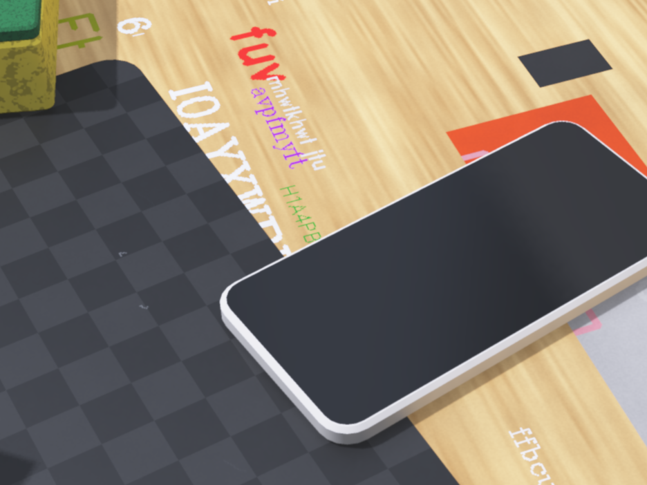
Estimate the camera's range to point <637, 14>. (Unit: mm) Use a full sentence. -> Point <637, 14> is at a depth of 565mm.
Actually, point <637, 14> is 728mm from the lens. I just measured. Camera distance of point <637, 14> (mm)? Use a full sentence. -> The depth at point <637, 14> is 728mm.
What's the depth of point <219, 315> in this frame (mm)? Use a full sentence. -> Seen from the camera, point <219, 315> lies at a depth of 593mm.
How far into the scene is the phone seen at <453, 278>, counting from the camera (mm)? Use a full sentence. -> The camera sees the phone seen at <453, 278> at a depth of 588mm.
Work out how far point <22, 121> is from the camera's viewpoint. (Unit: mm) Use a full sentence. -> Point <22, 121> is at a depth of 683mm.
